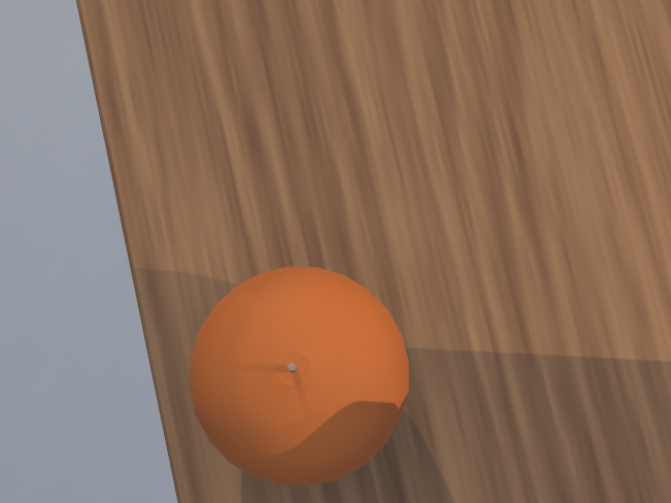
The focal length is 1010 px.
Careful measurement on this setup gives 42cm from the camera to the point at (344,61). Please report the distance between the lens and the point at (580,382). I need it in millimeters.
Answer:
394
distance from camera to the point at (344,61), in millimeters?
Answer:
420
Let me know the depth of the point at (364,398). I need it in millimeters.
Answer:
330
